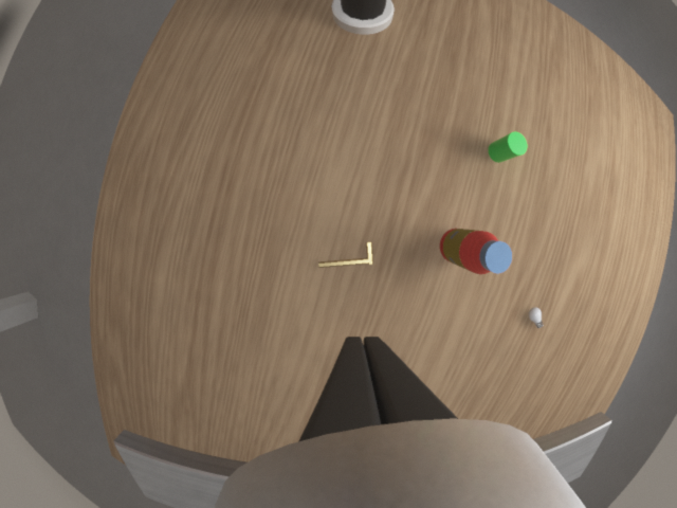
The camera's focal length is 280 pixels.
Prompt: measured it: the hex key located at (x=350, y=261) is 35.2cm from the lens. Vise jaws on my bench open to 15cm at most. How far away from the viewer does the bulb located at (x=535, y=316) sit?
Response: ~33.7cm.

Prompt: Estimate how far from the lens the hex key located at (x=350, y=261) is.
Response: 35.2cm.

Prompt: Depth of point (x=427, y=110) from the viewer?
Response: ~33cm.

